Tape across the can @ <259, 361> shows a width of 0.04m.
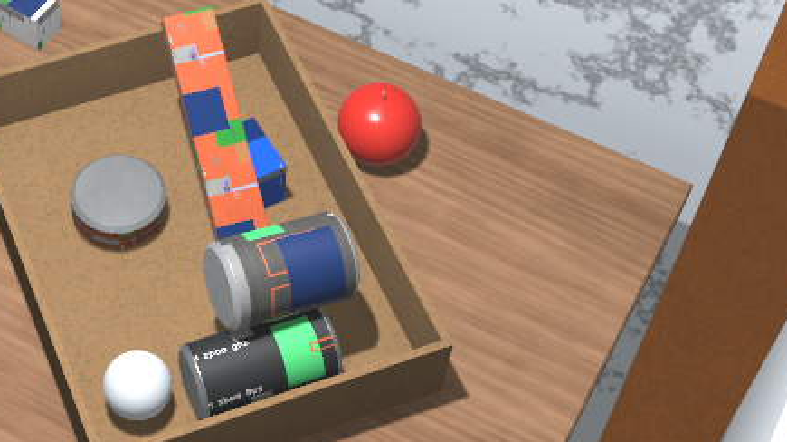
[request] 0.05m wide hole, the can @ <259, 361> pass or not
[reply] yep
